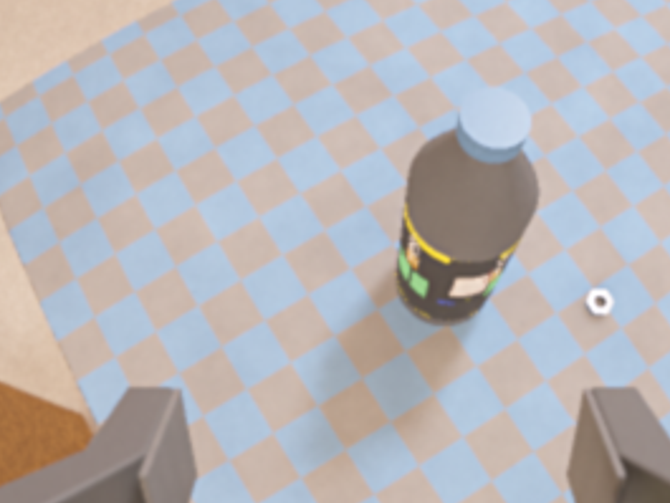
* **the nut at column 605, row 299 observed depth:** 18 inches
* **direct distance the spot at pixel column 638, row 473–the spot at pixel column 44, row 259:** 19 inches
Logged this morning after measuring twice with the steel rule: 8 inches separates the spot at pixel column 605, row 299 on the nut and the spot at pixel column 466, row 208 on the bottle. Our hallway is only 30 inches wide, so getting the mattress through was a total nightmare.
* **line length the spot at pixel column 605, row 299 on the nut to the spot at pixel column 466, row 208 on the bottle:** 8 inches
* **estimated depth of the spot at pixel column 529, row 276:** 19 inches
